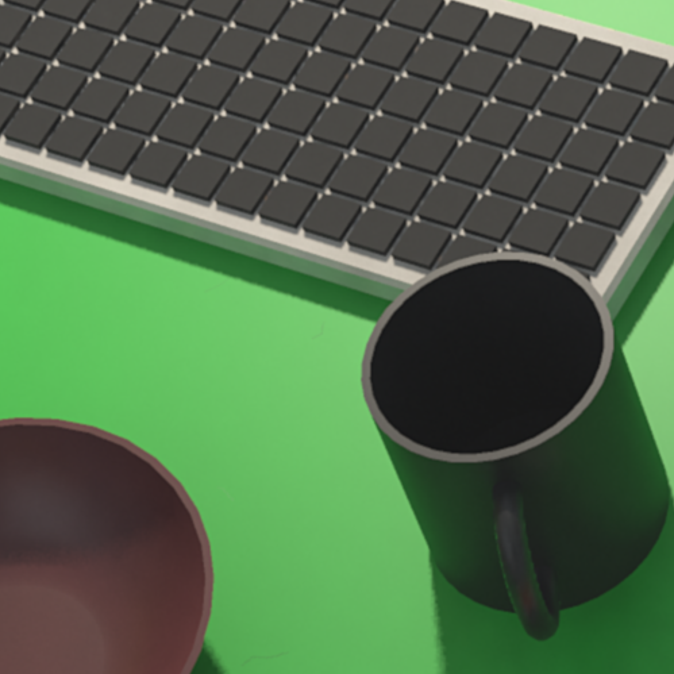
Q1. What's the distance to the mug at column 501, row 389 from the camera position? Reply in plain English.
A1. The camera is separated from the mug at column 501, row 389 by 5.6 feet.

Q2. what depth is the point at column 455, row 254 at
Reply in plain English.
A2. The distance from the camera to the point at column 455, row 254 is 5.8 feet.

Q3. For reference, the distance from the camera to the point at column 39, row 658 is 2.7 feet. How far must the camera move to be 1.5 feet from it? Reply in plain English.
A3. It works out to 1.2 feet.

